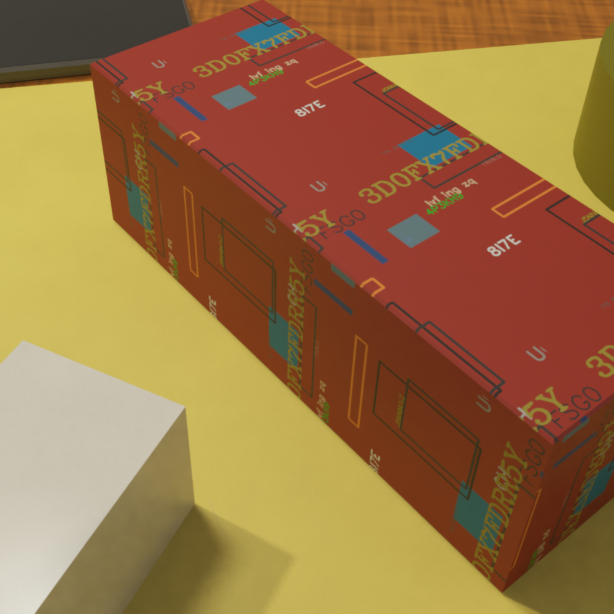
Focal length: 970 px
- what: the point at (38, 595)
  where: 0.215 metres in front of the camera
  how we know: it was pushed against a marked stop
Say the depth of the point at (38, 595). 0.215 metres
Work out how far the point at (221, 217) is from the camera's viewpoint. 0.299 metres
